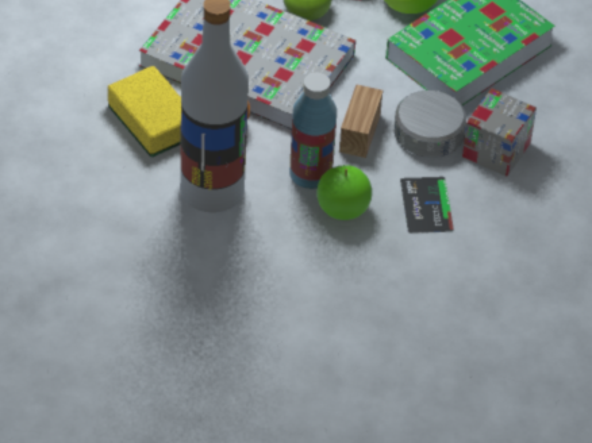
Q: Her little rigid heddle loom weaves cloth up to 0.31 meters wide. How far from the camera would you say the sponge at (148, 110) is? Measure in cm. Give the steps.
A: Real span ≈ 7.3 cm
Opposite edges: (127, 129), (173, 90)
Apparent span = √((173 − 127)² + (129 − 90)²) = 60 px
Focal length ≈ 2730 px
Depth = focal length × real span / apparent span = 2730 × 7.3 / 60 = 332.1 cm
